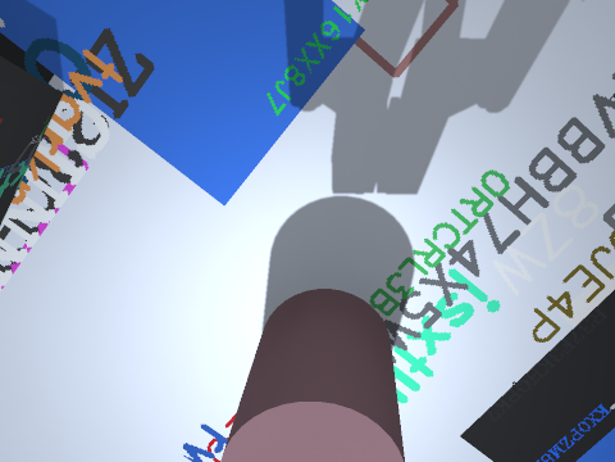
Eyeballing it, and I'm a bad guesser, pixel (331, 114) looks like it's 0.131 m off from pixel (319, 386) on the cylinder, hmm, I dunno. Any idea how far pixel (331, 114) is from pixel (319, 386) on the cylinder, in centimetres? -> Approx. 7.5 centimeters
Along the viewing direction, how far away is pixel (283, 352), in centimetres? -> Approx. 14.7 centimeters
